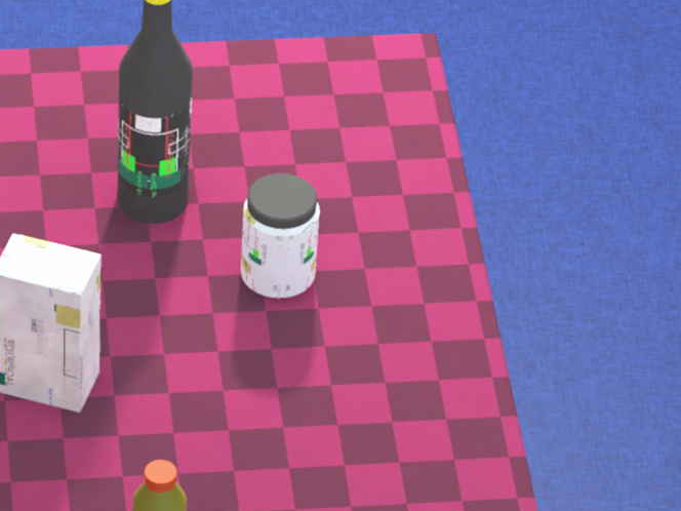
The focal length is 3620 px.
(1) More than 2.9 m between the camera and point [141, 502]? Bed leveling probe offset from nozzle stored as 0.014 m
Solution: yes
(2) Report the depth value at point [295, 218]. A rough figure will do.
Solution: Estimated at 3.7 m.
